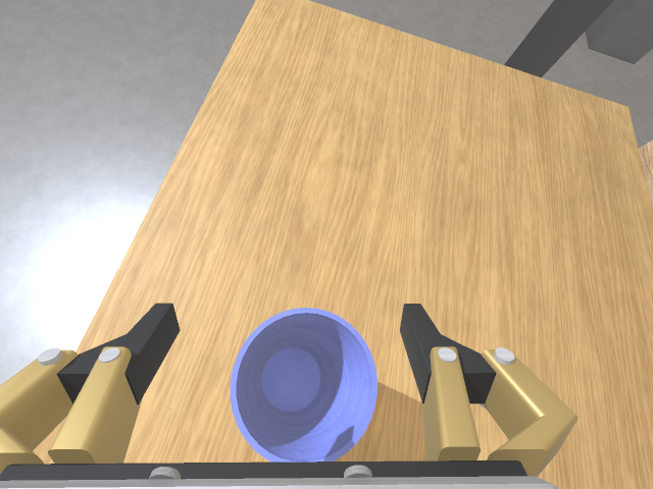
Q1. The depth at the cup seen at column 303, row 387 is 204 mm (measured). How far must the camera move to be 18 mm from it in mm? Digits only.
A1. 186

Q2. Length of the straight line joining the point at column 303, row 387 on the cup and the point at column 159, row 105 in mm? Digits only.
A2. 1160

